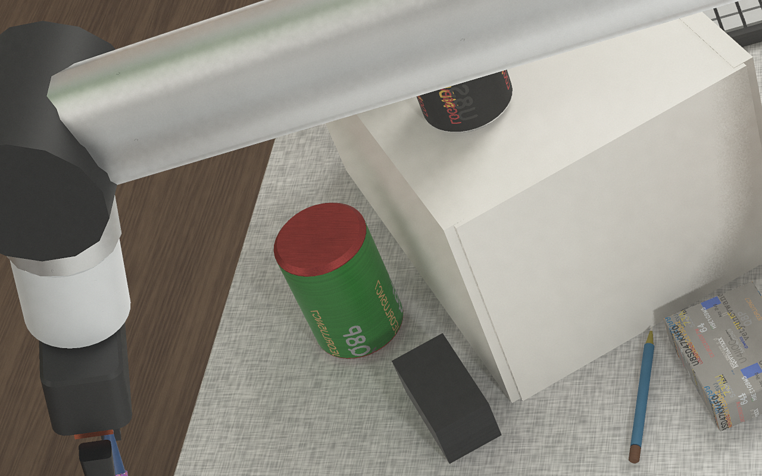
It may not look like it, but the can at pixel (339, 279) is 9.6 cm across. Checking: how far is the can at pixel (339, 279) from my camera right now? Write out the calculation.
Actual span = 9.6 cm, as given
Opposite edges: (297, 301), (382, 259)
Span in the image = sqrt((382 - 297)**2 + (301 - 259)**2) = 95 px
Focal length ~ 1680 px
Distance from the camera = focal length * actual span / span in the image = 1680 * 9.6 / 95 = 169.8 cm
